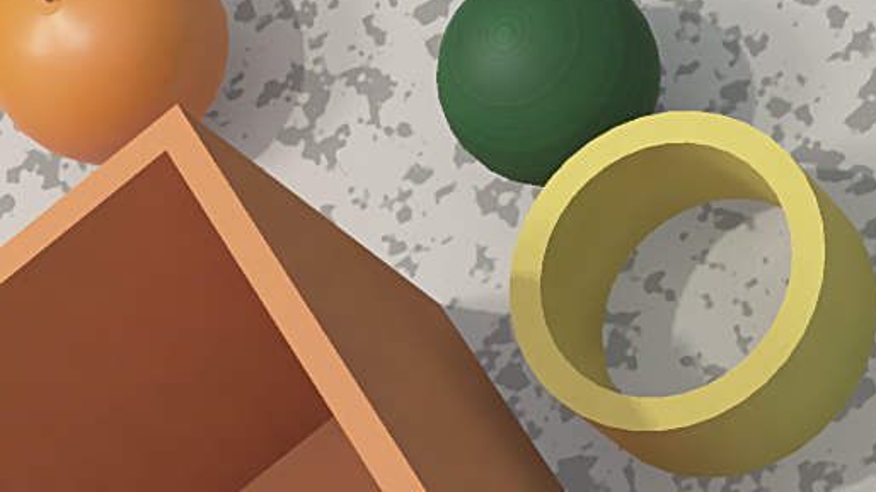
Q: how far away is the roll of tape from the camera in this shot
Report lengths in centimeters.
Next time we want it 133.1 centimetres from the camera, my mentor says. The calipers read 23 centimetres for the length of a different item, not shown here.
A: 106.7 centimetres
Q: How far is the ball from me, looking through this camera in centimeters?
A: 104.5 centimetres
